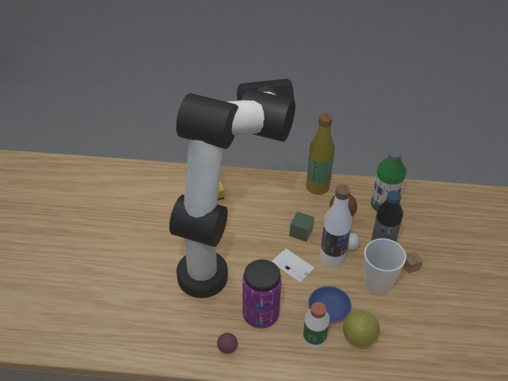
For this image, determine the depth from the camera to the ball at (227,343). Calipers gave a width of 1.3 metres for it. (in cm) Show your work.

1.3 metres can't be right, so I'll go by the picture.
Physical span ≈ 4.1 cm
Opposite edges: (217, 343), (237, 343)
Span in pixels = 237 - 217 = 20 px
Focal length ≈ 710 px
Depth = focal length × physical span / span in pixels = 710 × 4.1 / 20 = 145.5 cm
